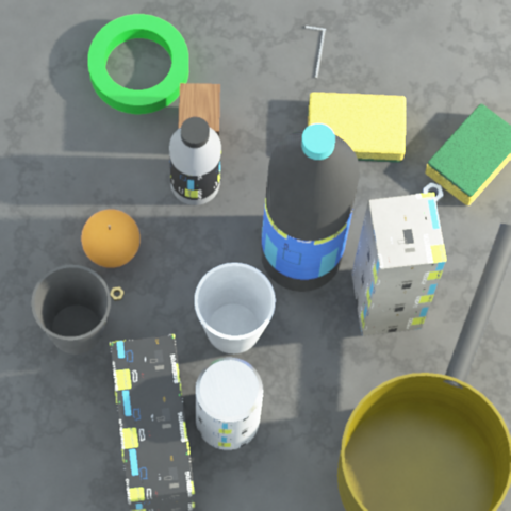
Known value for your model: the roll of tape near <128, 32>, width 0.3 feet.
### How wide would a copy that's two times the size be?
0.6 feet

